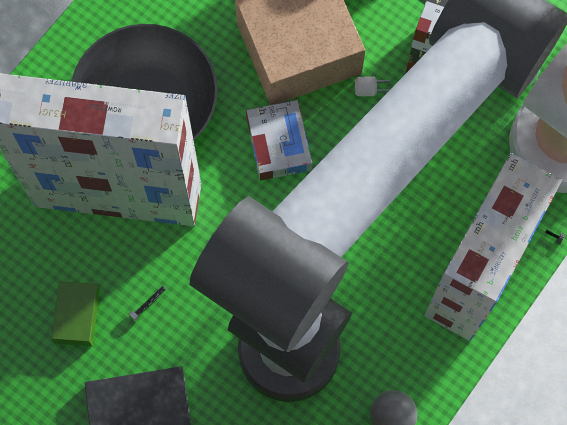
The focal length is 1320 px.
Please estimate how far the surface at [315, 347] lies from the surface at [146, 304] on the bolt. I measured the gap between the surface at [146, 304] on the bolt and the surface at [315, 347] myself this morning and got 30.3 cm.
30.3 cm
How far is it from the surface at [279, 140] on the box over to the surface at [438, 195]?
Approx. 21.3 cm
